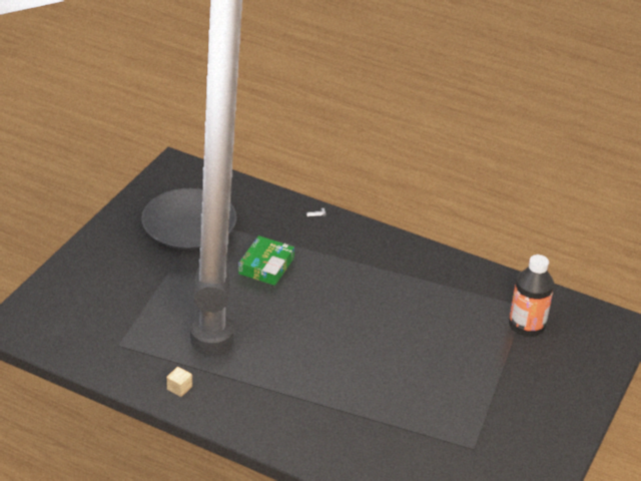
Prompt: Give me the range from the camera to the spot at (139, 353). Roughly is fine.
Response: 2.2 m

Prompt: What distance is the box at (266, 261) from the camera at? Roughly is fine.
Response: 2.4 m

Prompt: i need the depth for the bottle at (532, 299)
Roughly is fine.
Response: 2.3 m

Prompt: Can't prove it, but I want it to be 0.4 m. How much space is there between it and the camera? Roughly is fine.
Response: 2.3 m

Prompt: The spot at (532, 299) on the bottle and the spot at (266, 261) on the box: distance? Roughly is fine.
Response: 0.5 m

